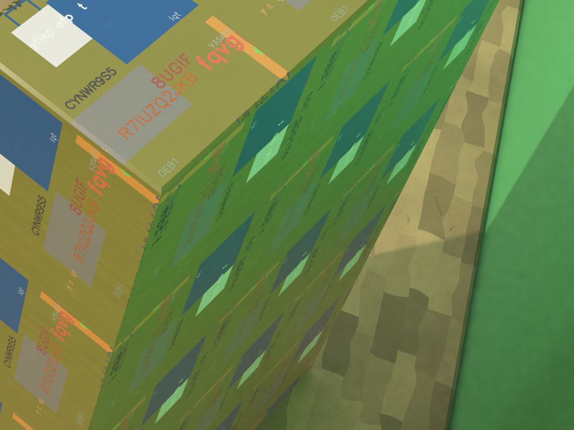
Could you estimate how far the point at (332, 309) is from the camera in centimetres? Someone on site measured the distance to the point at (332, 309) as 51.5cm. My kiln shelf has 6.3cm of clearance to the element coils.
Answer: 51.5
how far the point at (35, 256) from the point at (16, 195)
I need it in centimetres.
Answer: 1.4
